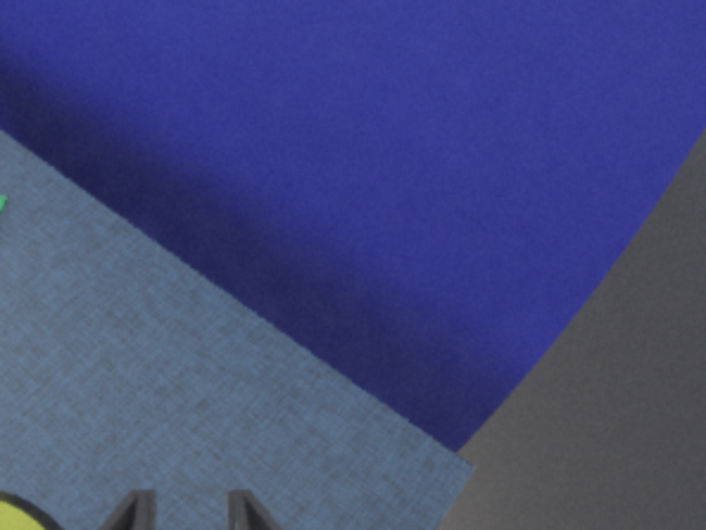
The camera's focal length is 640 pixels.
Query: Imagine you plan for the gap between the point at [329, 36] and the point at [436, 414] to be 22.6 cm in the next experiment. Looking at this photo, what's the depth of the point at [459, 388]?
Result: 50.8 cm
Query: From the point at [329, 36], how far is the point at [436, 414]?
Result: 33.2 cm
